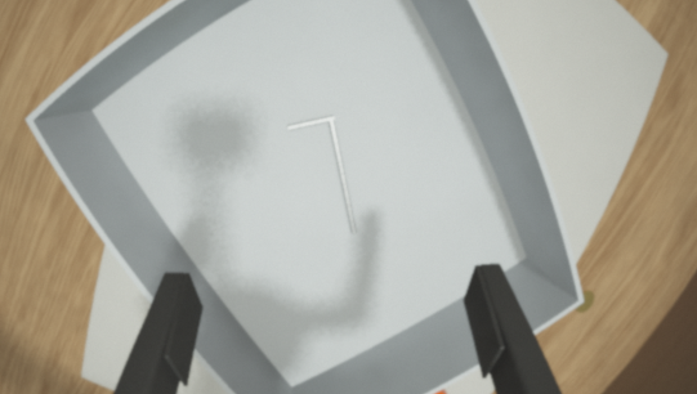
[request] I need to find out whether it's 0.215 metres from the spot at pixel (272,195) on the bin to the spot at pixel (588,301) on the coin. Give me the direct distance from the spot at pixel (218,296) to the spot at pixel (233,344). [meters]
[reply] 0.039
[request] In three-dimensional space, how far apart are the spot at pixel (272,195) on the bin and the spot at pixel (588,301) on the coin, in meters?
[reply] 0.297
